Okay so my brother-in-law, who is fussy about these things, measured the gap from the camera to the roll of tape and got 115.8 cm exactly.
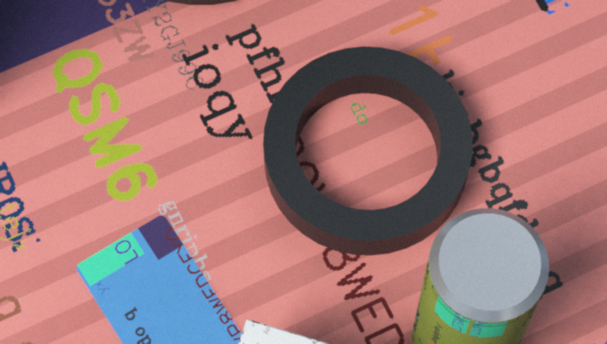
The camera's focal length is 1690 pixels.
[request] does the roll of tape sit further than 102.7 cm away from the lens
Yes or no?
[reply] Yes.
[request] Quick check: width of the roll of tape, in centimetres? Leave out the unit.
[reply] 14
